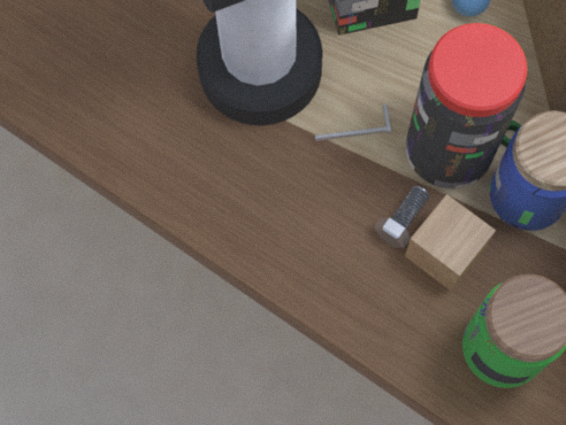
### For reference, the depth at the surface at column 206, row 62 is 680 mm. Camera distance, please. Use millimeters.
From what you told me, 680 mm.

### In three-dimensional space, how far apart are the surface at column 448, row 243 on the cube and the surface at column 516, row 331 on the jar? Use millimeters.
Straight line: 86 mm.

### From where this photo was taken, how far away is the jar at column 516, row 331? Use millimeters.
It's 562 mm away.

